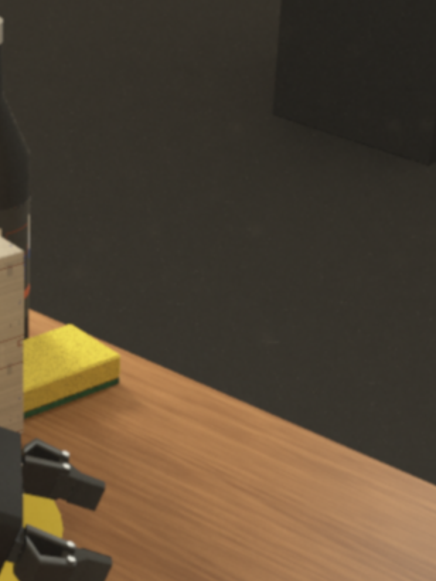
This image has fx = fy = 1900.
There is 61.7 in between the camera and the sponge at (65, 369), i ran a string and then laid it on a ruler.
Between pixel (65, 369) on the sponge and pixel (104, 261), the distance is 92.6 in.
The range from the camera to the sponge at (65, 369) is 61.7 in.
